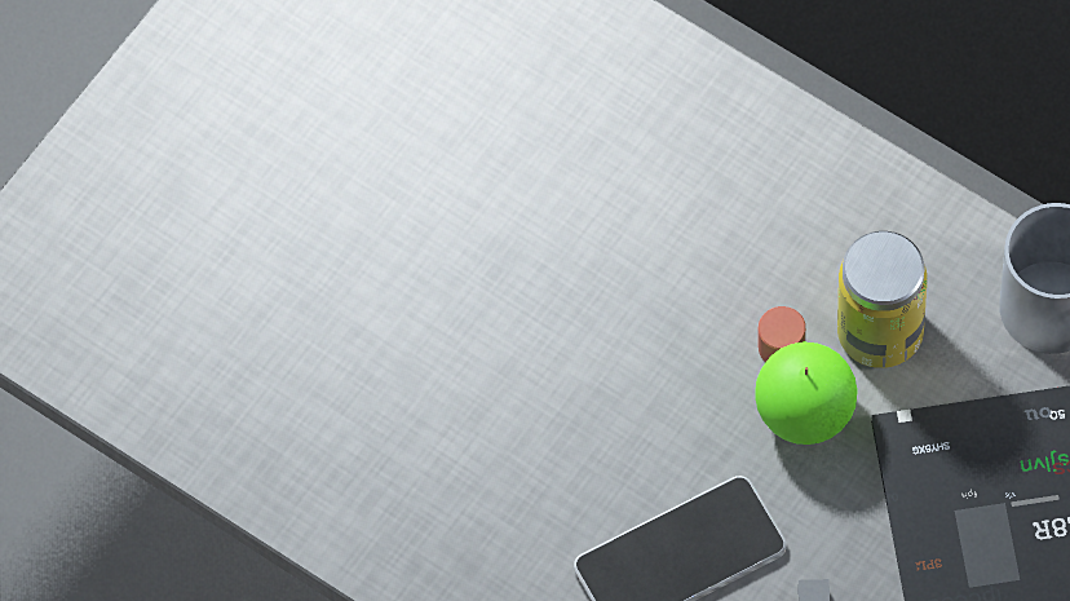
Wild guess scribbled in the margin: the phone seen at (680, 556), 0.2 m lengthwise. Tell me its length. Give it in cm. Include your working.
Depth ≈ 392.2 cm
Edge pixels: (592, 600), (768, 510)
Span in the image = √((768 - 592)² + (600 - 510)²) = 198 px
Focal length ≈ 5210 px
Physical span = depth × span in the image / focal length = 392.2 × 198 / 5210 = 14.9 cm
